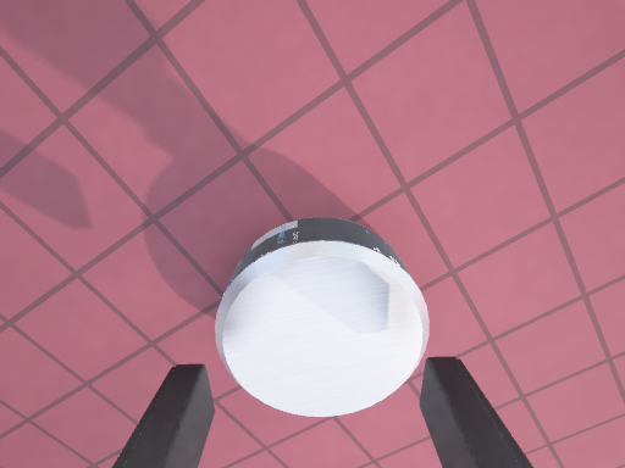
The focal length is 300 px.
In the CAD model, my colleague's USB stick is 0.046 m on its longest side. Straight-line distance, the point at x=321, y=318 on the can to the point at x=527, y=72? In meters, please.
The distance is about 0.12 m.

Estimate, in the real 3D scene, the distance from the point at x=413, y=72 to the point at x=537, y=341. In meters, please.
roughly 0.15 m

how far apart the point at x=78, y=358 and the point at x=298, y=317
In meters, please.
~0.13 m

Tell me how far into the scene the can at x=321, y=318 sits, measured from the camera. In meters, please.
The can at x=321, y=318 sits about 0.11 m away.

